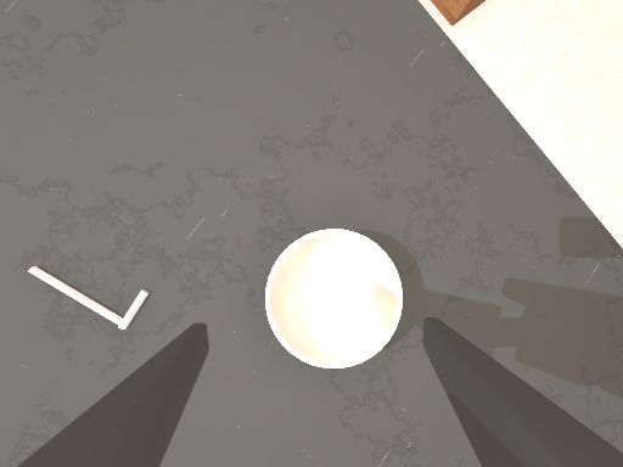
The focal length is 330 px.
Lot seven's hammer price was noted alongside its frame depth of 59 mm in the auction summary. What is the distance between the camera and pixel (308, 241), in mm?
213
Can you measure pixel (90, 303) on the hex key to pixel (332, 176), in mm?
186
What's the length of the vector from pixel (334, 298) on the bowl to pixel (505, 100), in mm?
1233
